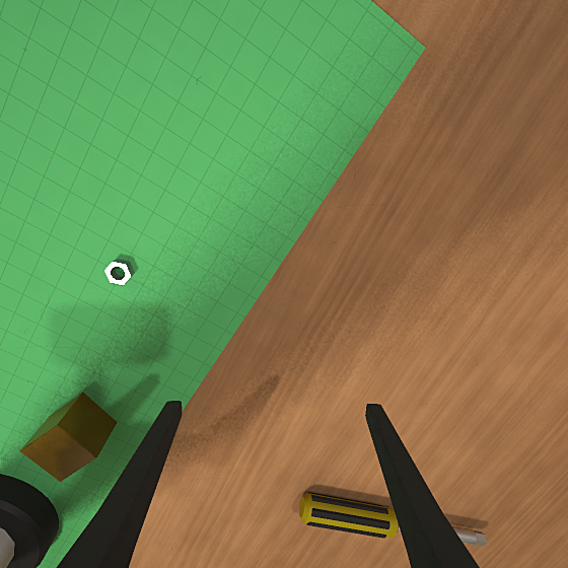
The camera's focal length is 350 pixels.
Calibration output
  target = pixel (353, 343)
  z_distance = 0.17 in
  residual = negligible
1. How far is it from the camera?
0.17 in can't be right. It looks like about 9.2 in.
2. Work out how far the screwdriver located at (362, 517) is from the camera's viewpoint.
10.4 in
